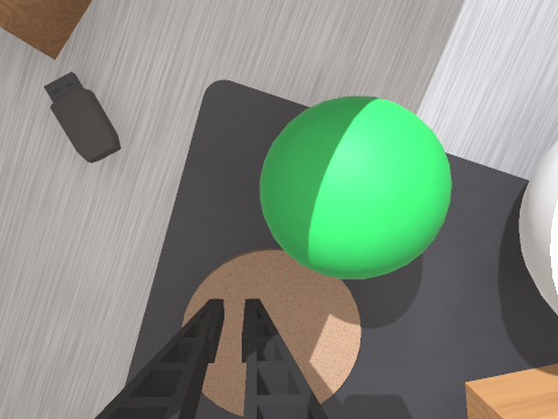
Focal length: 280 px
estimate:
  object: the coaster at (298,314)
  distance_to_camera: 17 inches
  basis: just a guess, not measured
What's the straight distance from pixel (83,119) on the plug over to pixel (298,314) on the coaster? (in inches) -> ~5 inches
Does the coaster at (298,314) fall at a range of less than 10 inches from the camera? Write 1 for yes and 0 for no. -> 1
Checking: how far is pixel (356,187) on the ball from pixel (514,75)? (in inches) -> ~5 inches
